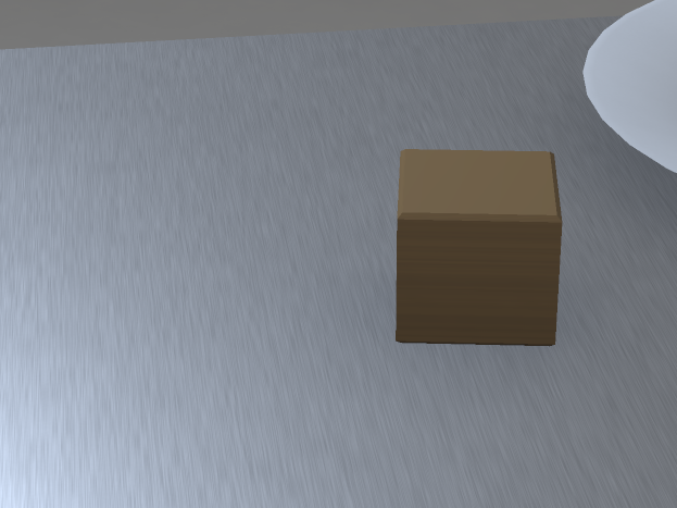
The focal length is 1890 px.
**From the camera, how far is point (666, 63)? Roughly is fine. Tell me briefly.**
58 cm or so.

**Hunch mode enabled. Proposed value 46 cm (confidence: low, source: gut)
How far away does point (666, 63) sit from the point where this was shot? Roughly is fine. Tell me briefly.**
Around 58 cm.

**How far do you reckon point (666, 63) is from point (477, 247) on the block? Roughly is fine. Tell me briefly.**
My estimate is 16 cm.

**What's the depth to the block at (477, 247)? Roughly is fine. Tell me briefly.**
Maybe 44 cm.

